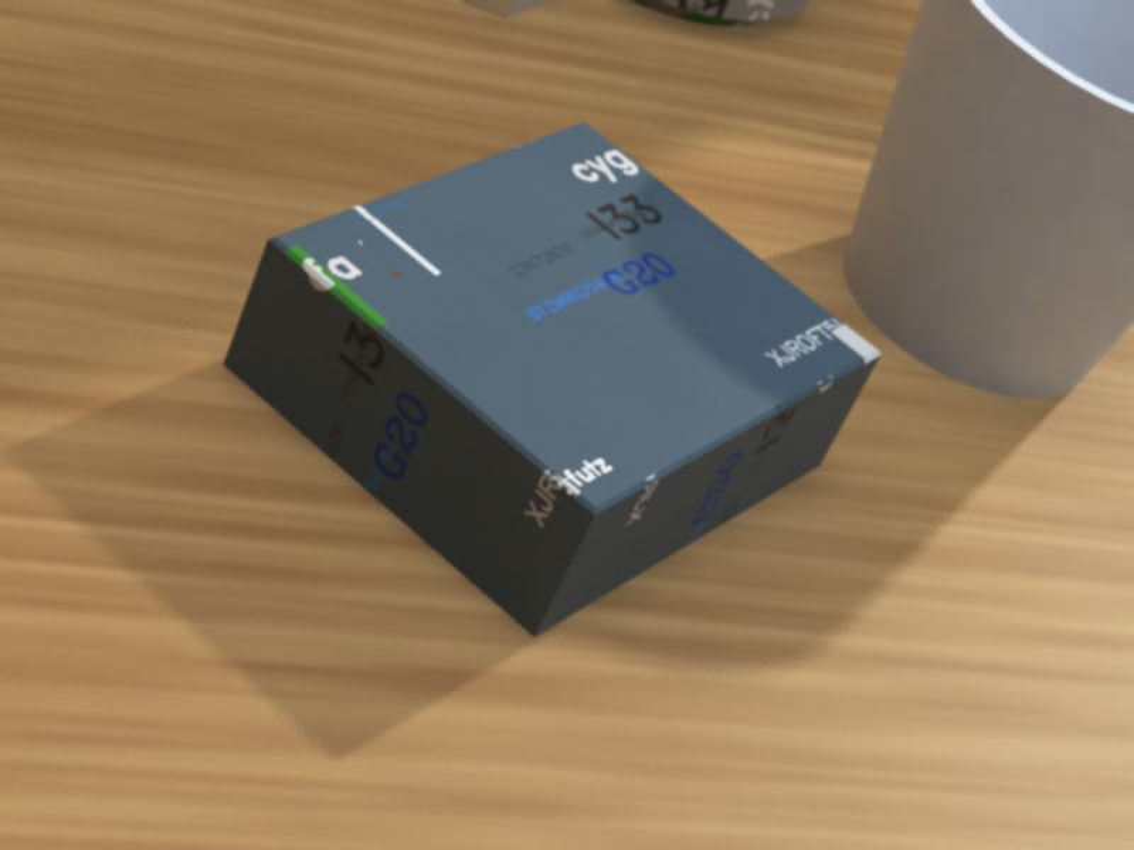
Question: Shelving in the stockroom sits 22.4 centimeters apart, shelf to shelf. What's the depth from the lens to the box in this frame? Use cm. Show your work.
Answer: Actual span: about 8.6 cm
Edges: (372, 201), (732, 517)
Apparent span = sqrt((732 - 372)^2 + (517 - 201)^2) = 479 px
Focal length: about 2630 px
Distance = focal length * actual span / apparent span = 2630 * 8.6 / 479 = 47.2 cm
